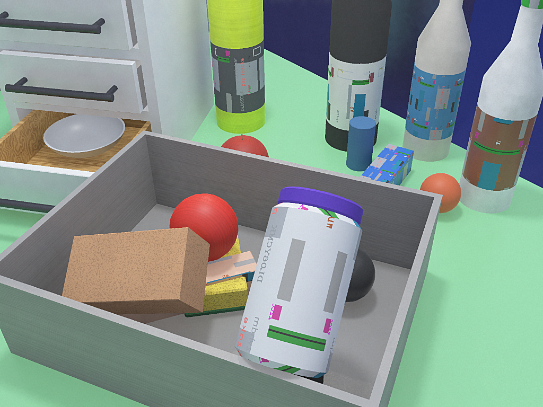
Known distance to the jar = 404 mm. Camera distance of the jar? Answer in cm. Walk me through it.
Depth = 40.4 cm (as stated)
So the depth is 40.4 cm.
